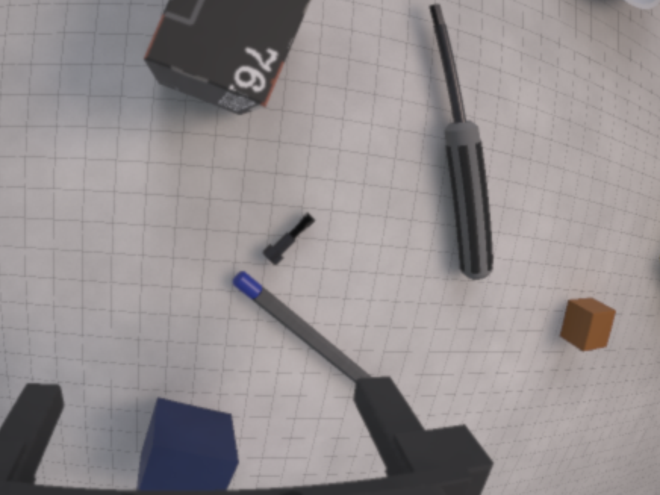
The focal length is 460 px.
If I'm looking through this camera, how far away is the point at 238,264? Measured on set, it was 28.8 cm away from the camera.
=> 28.8 cm.
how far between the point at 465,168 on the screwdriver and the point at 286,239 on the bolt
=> Approx. 12.5 cm.
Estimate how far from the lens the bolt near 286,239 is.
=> Approx. 28.3 cm.
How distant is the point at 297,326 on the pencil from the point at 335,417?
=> Approx. 9.2 cm.
